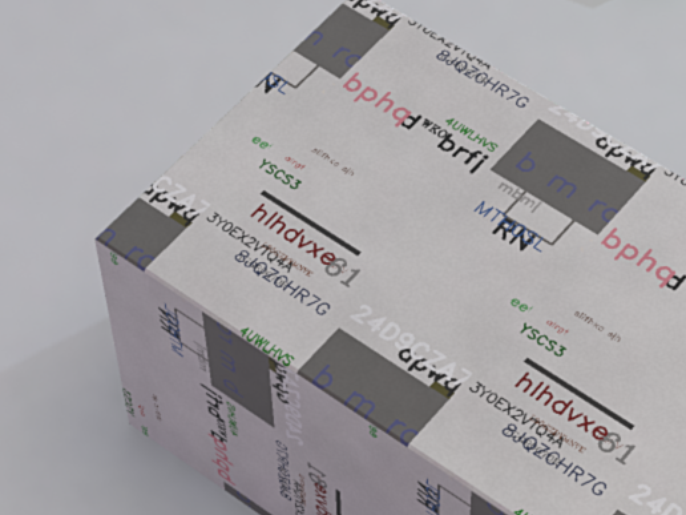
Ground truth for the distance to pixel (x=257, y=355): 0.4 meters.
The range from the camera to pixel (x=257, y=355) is 0.4 meters.
